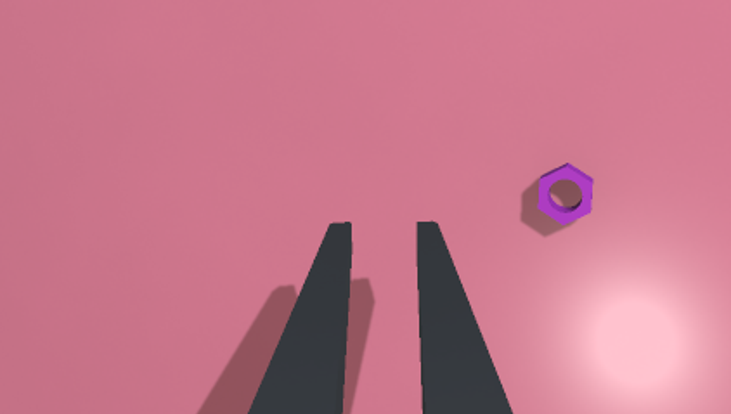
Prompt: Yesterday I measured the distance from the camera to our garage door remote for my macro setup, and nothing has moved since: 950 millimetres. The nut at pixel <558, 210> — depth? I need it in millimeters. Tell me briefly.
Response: The nut at pixel <558, 210> sits 153 millimetres from the camera.

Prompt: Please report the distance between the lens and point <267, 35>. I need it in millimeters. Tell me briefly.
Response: Point <267, 35> is at a depth of 167 millimetres.

